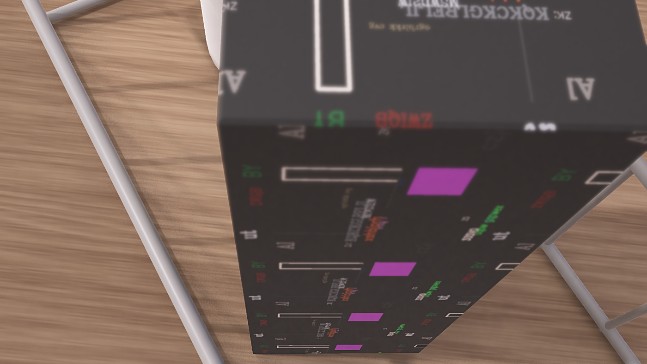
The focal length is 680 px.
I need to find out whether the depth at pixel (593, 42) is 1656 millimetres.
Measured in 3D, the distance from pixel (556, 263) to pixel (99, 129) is 214 millimetres.
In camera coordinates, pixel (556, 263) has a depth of 322 millimetres.
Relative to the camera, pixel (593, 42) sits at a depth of 118 millimetres.
